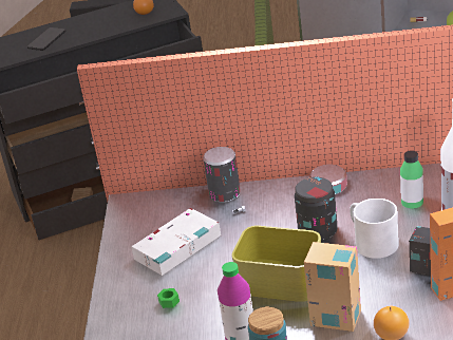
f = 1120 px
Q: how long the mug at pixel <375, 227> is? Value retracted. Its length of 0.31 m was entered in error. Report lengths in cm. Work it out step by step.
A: Distance ≈ 235.6 cm
Endpoints: (371, 198), (380, 257)
Apparent size = √((380 − 371)² + (257 − 198)²) = 60 px
True size = distance × apparent size ÷ focal length = 235.6 × 60 ÷ 1120 = 12.6 cm
